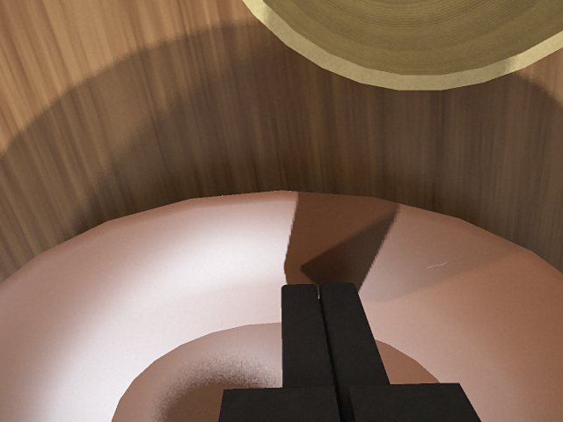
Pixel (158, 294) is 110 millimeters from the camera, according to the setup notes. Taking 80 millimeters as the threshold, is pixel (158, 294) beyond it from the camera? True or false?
true
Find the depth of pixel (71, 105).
101 millimeters
